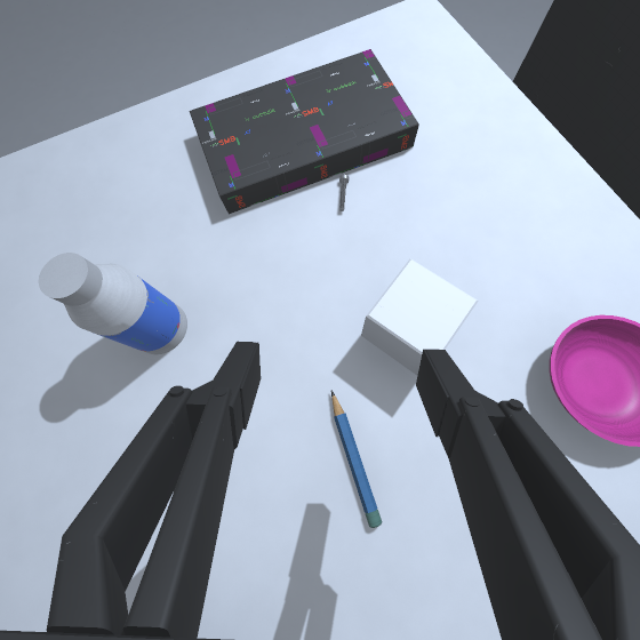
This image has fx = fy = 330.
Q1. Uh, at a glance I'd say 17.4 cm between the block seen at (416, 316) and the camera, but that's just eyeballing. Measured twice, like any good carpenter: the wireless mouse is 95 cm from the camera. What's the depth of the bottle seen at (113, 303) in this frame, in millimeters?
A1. 217 mm

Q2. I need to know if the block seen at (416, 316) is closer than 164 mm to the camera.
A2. no

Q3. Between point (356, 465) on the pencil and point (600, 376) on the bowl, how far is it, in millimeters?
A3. 210 mm

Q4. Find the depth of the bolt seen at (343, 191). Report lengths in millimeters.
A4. 332 mm

